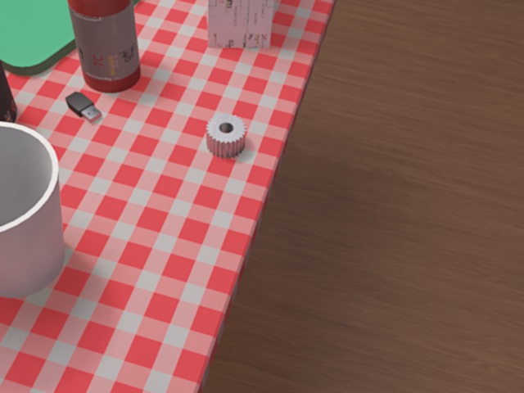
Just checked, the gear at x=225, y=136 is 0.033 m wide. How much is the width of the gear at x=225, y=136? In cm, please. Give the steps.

Physical span = 3.3 cm (from the question)
There's nothing to calculate: the width is 3.3 cm.
